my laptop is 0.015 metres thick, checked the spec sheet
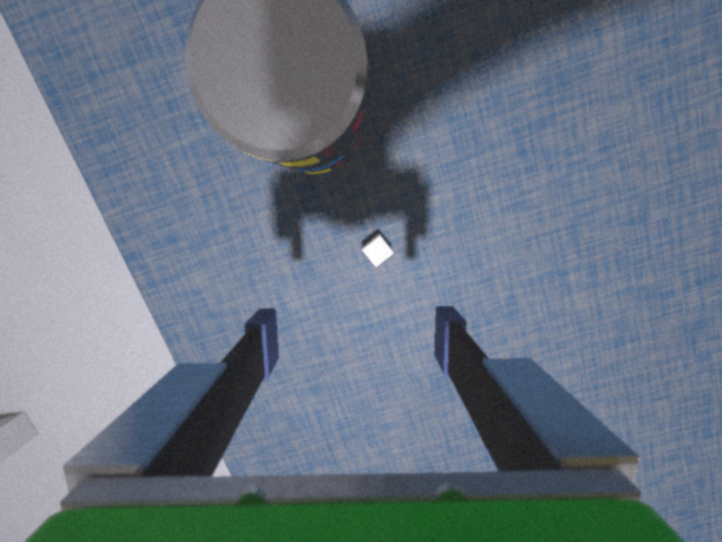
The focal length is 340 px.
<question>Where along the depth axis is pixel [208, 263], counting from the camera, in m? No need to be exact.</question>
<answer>0.26</answer>
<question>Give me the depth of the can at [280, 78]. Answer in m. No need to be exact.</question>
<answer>0.14</answer>
